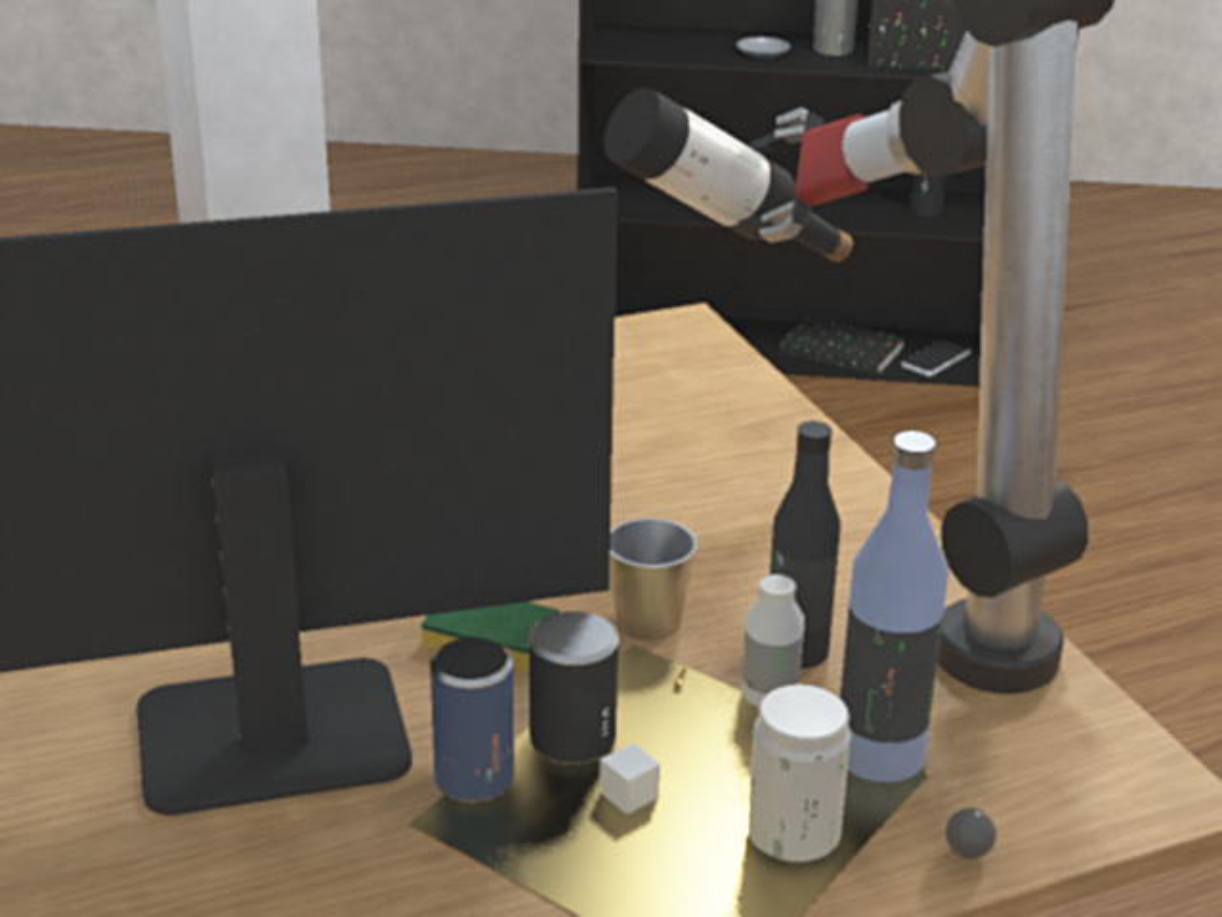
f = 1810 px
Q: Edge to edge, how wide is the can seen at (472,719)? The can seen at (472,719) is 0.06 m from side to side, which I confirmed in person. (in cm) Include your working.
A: Physical size ~ 6.0 cm (your figure)
No estimate is needed, so the answer is 6.0 cm.
